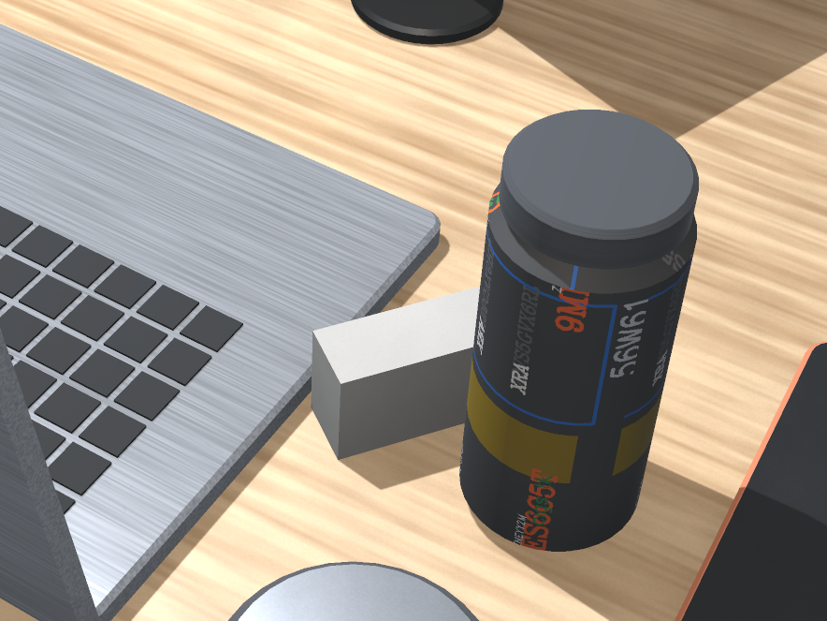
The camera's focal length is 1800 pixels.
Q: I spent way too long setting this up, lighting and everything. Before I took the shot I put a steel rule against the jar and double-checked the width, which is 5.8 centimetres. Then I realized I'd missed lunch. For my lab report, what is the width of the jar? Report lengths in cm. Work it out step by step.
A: Actual size = 5.8 cm, as given
Answer: 5.8 cm
